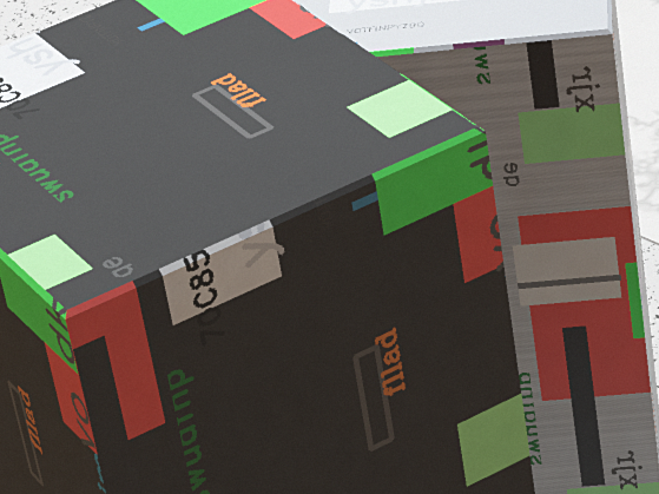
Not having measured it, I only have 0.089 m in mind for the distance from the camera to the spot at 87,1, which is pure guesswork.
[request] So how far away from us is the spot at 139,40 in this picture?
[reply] ~0.497 m
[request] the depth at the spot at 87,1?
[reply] ~0.99 m
